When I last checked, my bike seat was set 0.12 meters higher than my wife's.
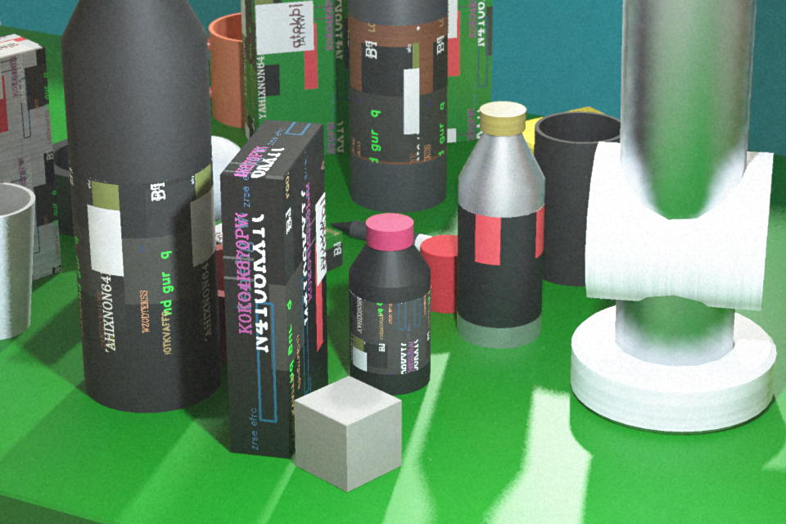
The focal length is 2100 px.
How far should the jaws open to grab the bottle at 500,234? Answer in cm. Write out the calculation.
Distance ~ 138.2 cm
Endpoints: (458, 224), (543, 226)
Size in pixels = sqrt((543 - 458)**2 + (226 - 224)**2) = 85 px
Actual size = distance * size in pixels / focal length = 138.2 * 85 / 2100 = 5.6 cm
